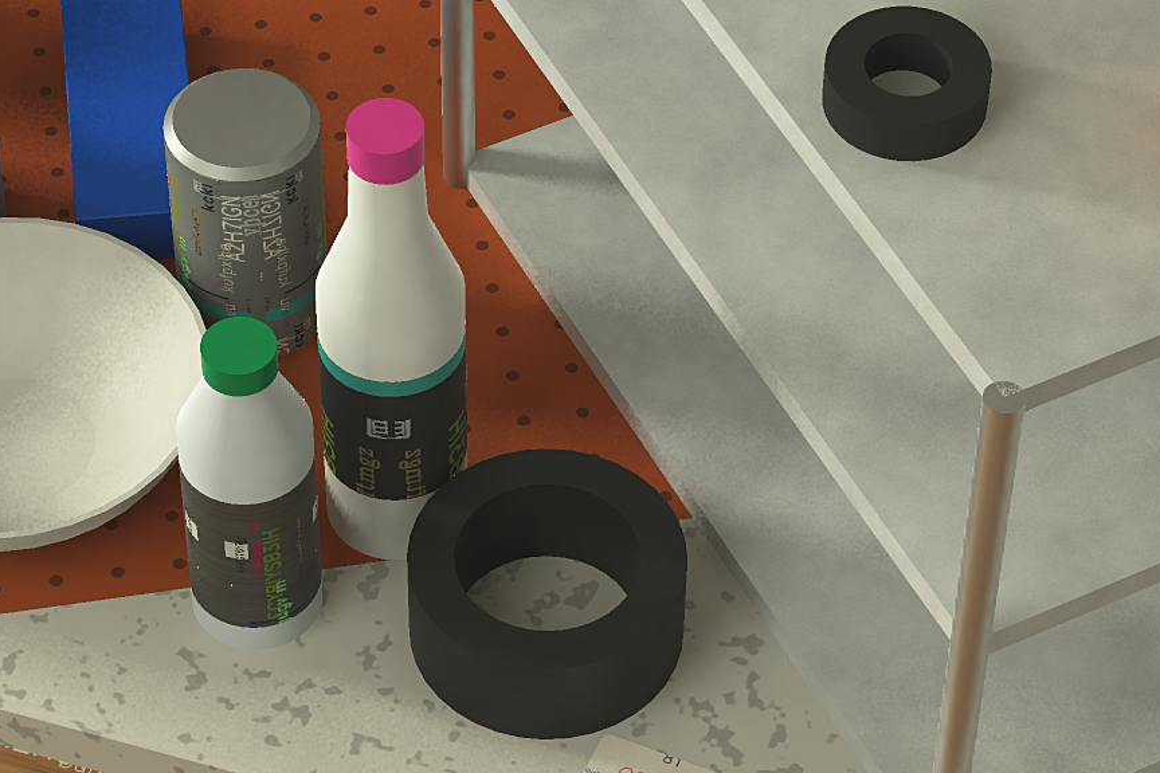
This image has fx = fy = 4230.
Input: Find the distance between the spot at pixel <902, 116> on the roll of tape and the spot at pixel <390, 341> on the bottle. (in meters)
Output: 0.26 meters.
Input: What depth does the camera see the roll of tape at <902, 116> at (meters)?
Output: 1.51 meters.
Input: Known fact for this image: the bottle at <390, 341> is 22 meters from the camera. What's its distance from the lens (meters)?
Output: I think there's been a mix-up: it looks like 1.67 meters, not 22 meters.
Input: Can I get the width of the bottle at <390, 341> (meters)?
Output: 0.06 meters.
